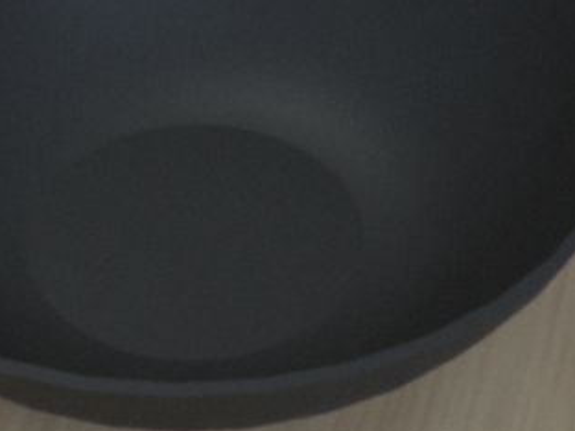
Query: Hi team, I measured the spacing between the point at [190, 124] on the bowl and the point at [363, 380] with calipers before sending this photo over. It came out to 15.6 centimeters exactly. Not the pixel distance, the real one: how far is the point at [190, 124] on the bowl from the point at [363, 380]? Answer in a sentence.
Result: The Euclidean distance from the point at [190, 124] on the bowl to the point at [363, 380] measures 15.6 centimeters.
